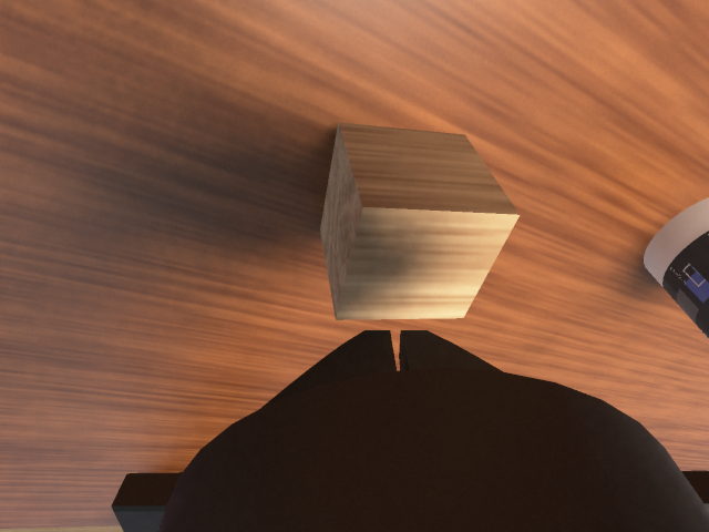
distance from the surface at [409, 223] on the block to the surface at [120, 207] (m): 0.102
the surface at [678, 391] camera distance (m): 0.356
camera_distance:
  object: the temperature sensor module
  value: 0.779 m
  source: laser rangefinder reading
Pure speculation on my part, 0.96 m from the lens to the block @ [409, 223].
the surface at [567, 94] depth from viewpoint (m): 0.151
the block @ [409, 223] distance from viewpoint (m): 0.119
